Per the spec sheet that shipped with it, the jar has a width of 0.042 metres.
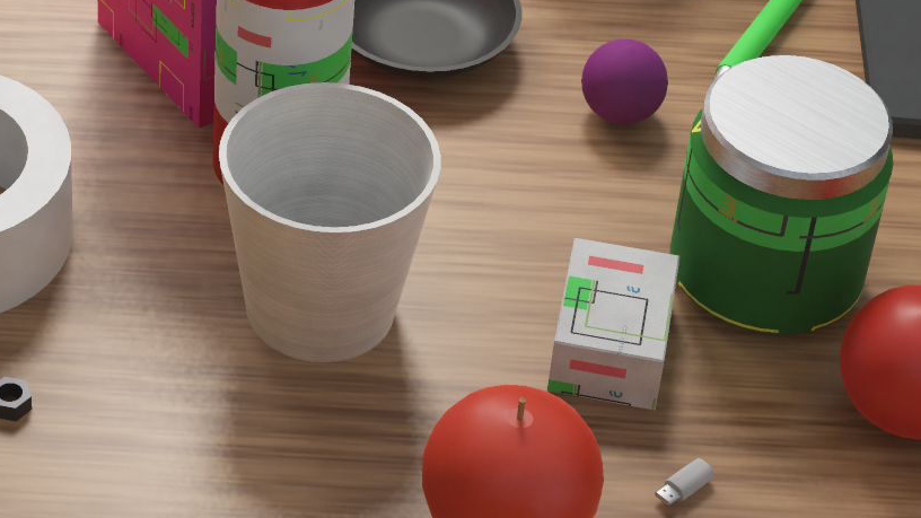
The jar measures 0.042 metres across.
